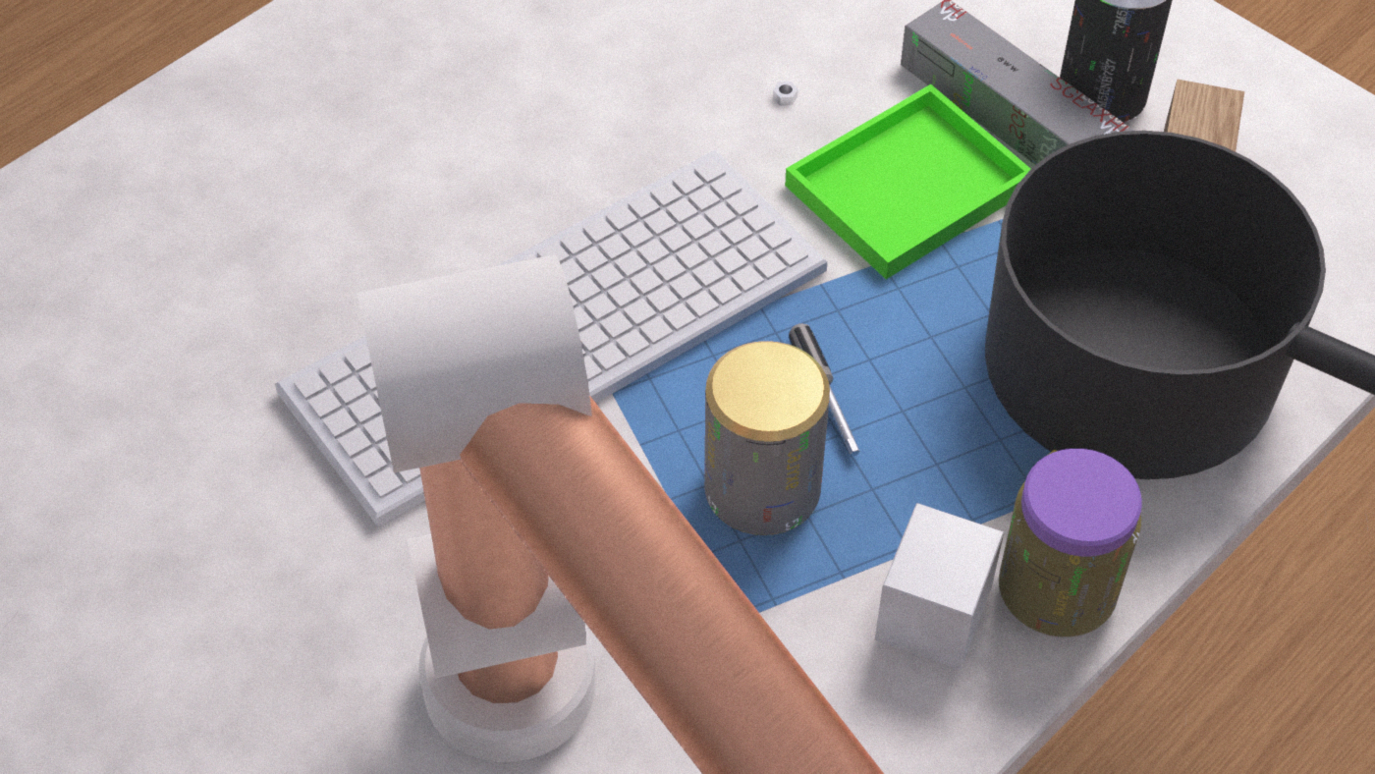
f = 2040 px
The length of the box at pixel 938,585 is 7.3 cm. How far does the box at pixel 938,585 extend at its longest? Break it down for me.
Real size ≈ 7.3 cm (as stated)
There's nothing to calculate: the length is 7.3 cm.
